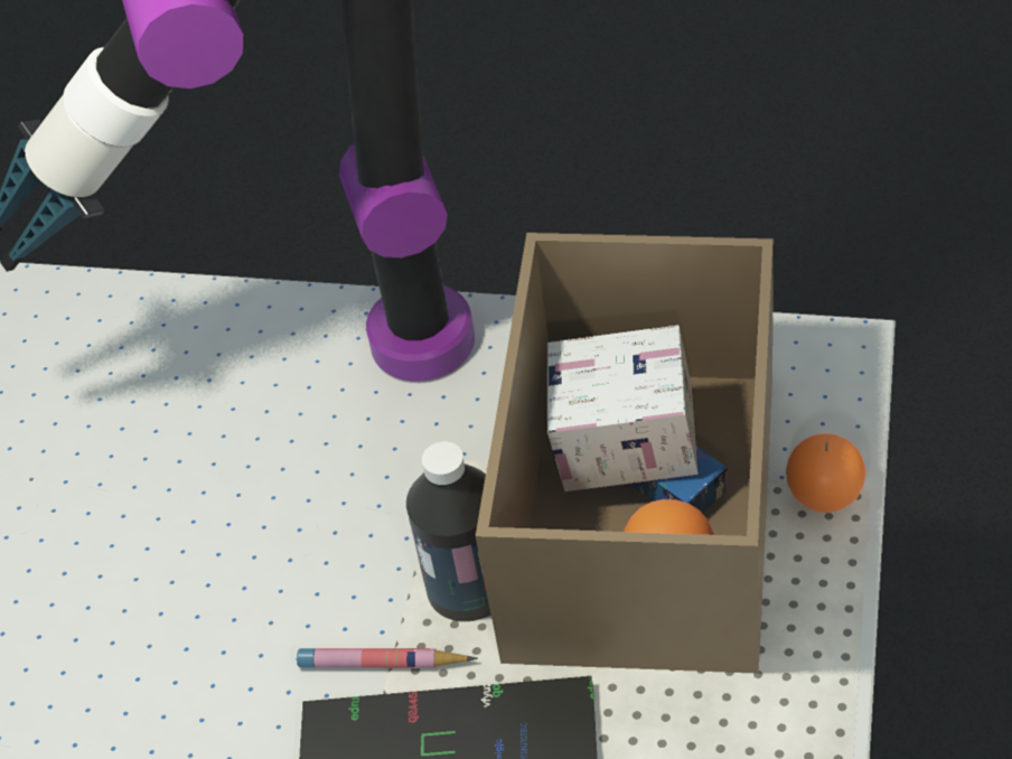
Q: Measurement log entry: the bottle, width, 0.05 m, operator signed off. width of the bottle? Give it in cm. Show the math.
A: Physical size = 5.0 cm (your figure)
No estimate is needed, so the answer is 5.0 cm.
